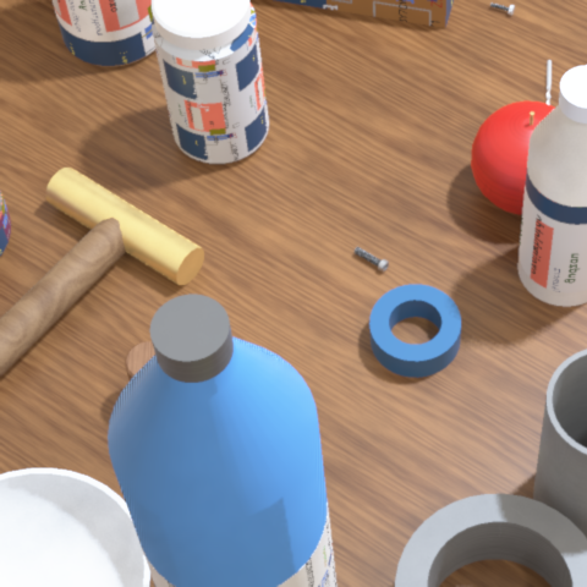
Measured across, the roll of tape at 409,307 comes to 2.1 in.
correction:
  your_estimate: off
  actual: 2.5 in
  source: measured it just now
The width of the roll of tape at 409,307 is 2.5 in.
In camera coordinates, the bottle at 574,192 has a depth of 39.7 in.
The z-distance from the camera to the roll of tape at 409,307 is 43.5 in.
